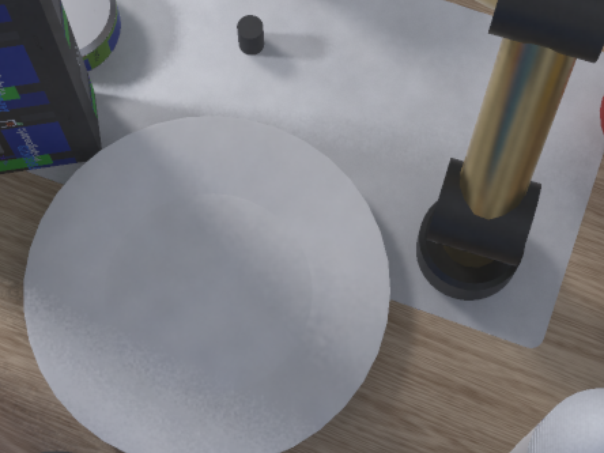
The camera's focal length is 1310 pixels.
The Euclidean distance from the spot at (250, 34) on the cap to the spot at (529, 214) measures 26.7 cm.
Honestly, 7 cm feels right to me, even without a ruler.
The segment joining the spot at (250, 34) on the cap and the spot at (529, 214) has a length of 26.7 cm.
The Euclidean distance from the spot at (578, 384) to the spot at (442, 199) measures 18.5 cm.
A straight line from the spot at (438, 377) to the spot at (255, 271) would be 15.2 cm long.
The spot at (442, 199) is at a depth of 84.4 cm.
